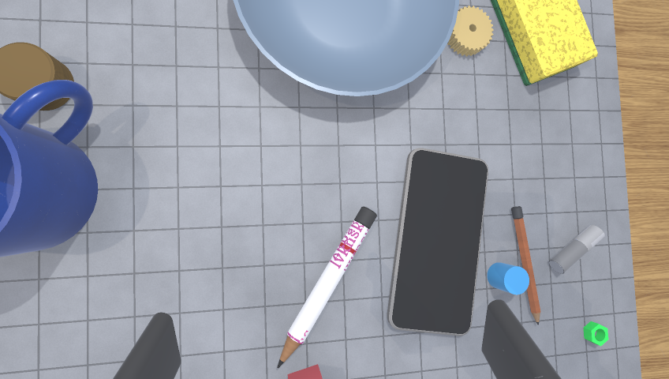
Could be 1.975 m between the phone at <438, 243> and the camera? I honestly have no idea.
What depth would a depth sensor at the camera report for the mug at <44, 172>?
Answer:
Approximately 0.202 m.
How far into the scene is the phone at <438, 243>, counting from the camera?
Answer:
Approximately 0.296 m.
